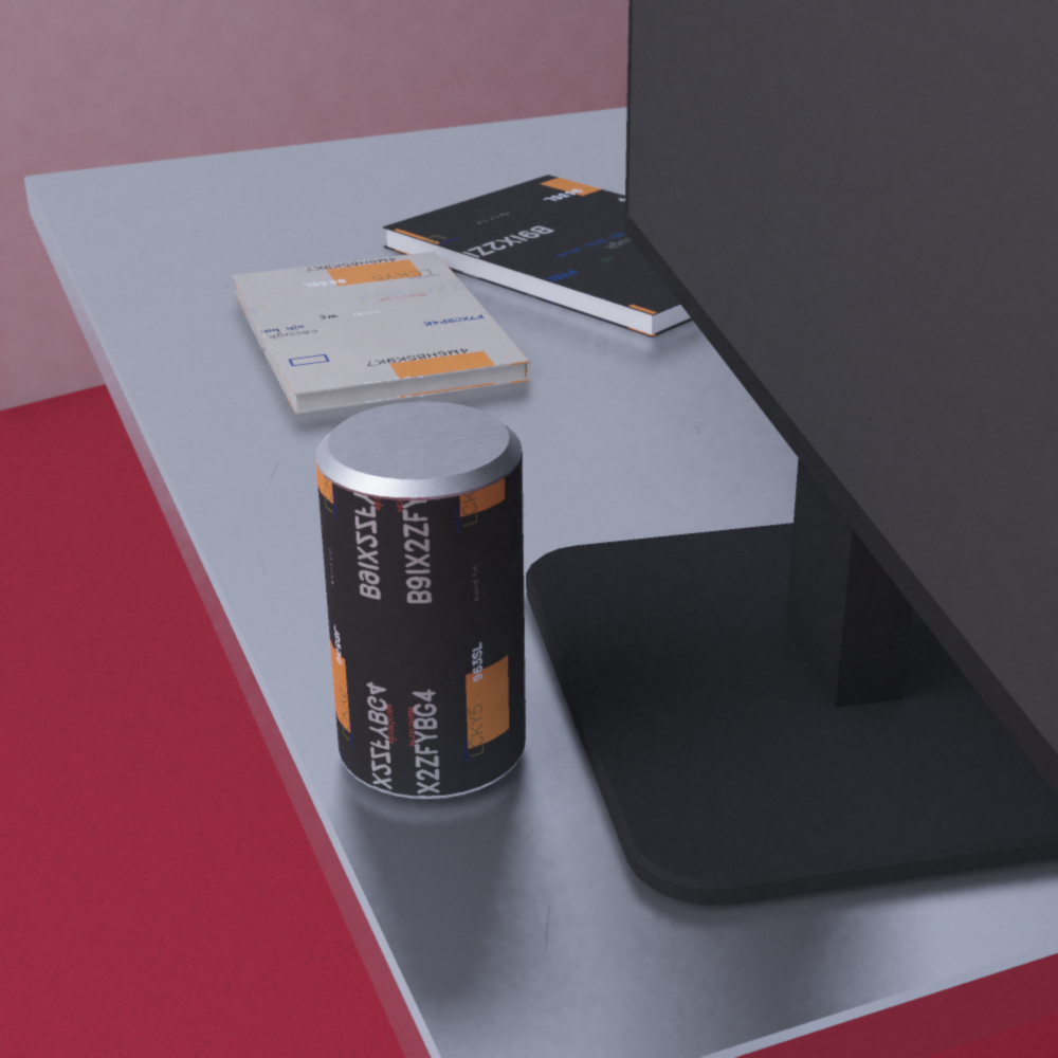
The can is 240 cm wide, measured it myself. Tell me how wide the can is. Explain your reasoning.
240 cm can't be right, so I'll go by the picture.
Distance from the camera: about 54.6 cm
Endpoints: (327, 603), (524, 599)
Size in pixels = sqrt((524 - 327)^2 + (603 - 599)^2) = 197 px
Focal length: about 1670 px
Physical size = distance from the camera * size in pixels / focal length = 54.6 * 197 / 1670 = 6.4 cm
